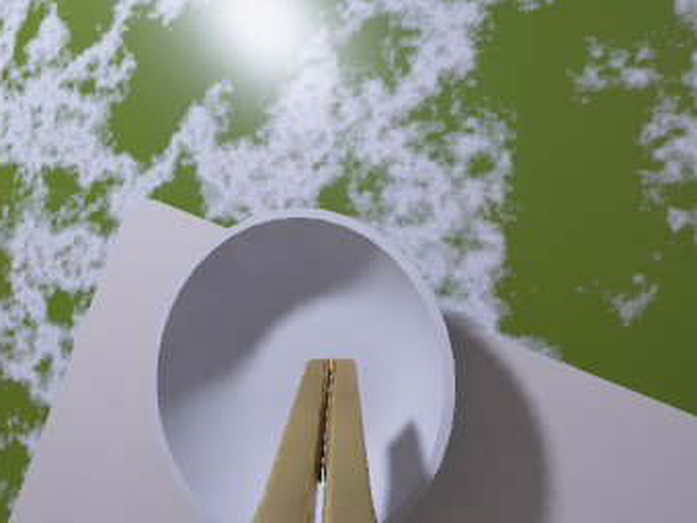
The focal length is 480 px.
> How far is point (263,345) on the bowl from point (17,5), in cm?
about 23.6 cm
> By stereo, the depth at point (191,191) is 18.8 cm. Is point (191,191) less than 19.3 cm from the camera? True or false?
true
